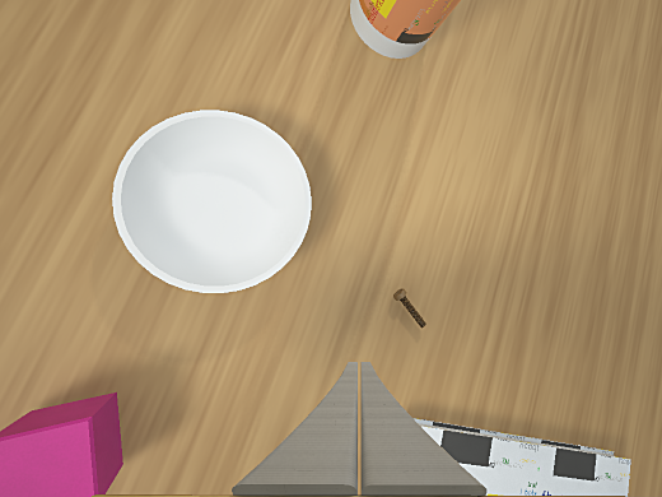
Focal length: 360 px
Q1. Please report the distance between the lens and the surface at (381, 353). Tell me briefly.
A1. That's 201 mm.

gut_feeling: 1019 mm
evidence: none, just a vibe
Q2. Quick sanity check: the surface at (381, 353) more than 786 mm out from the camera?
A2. No

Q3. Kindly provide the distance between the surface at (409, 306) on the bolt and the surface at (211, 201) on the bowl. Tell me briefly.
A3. Around 116 mm, point to point.

